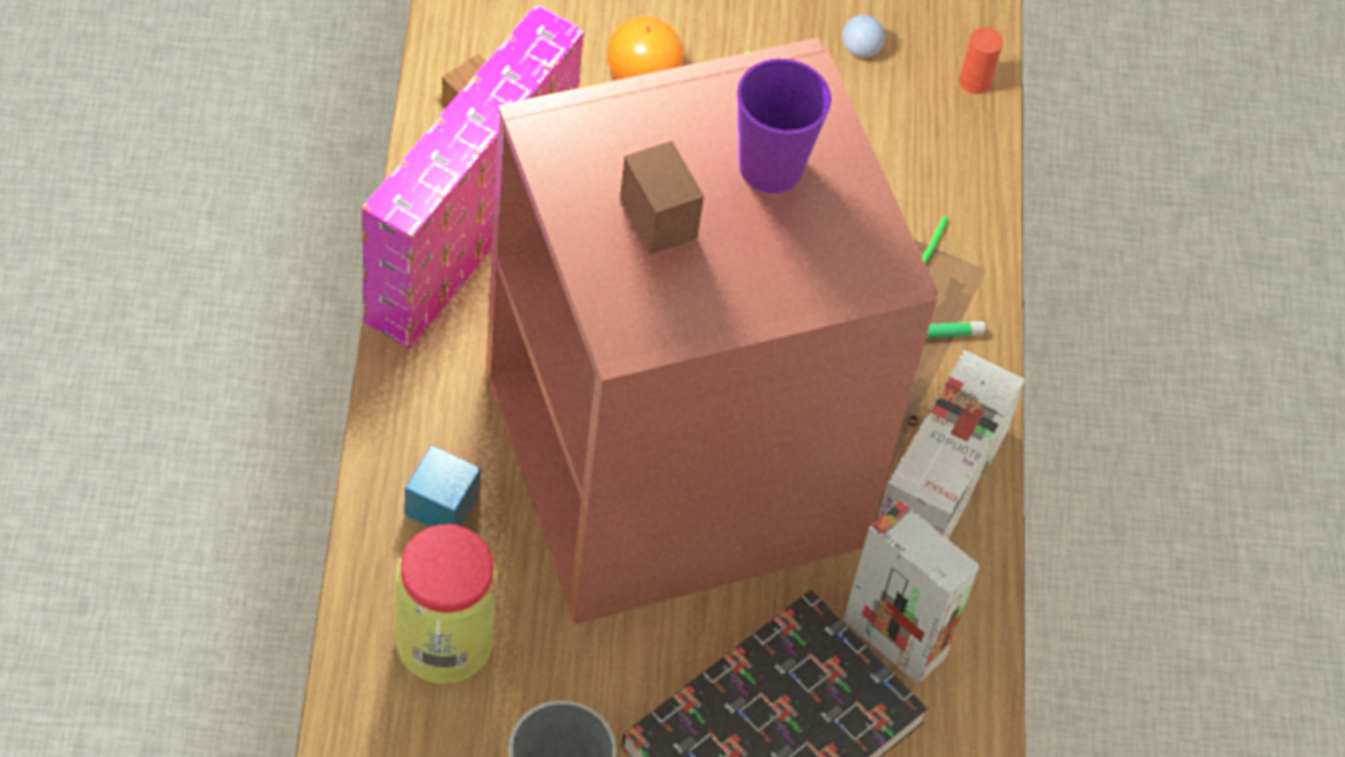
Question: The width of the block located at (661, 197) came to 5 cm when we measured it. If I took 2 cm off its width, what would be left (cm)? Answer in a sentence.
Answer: That would be 3 cm.

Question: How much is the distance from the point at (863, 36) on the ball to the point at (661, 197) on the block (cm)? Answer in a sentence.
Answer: Going straight from the point at (863, 36) on the ball to the point at (661, 197) on the block covers 59 cm.

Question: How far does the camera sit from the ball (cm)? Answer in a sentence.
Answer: The camera is separated from the ball by 238 cm.

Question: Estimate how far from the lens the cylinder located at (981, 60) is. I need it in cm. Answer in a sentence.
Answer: The camera sees the cylinder located at (981, 60) at a depth of 236 cm.

